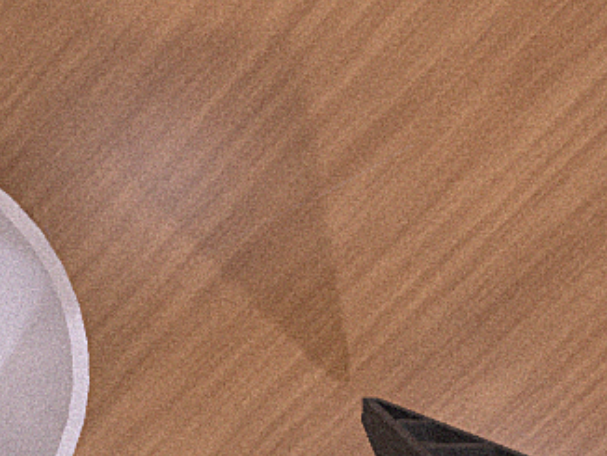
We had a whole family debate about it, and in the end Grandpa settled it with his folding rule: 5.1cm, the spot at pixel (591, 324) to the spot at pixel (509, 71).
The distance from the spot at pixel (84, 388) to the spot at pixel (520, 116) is 9.3cm.
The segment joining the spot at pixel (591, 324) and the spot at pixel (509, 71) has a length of 5.1cm.
